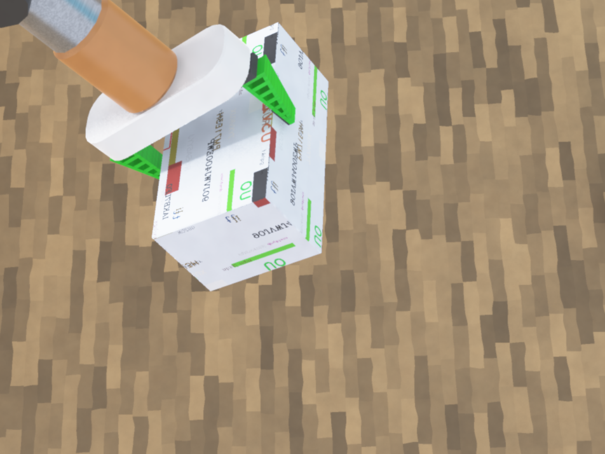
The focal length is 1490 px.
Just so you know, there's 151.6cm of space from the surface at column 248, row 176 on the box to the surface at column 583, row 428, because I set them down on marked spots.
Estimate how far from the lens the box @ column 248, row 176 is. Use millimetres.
1129
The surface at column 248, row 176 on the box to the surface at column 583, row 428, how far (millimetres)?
1516
